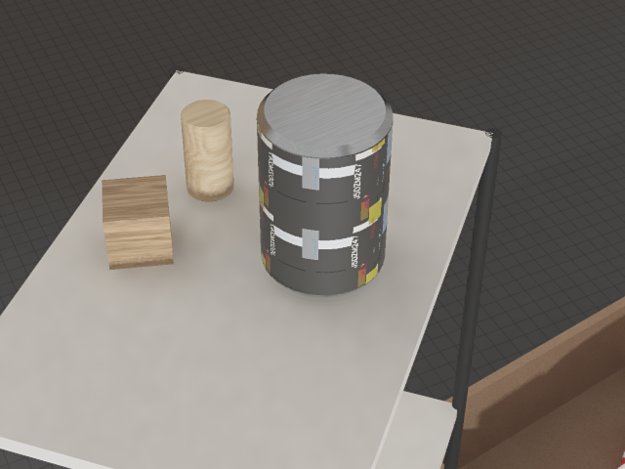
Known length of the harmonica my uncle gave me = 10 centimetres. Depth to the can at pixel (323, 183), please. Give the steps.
True span ≈ 12.6 cm
Opposite edges: (324, 74), (324, 295)
Span in the image = 295 − 74 = 221 px
Focal length ≈ 1250 px
Depth = focal length × true span / span in the image = 1250 × 12.6 / 221 = 71.3 cm
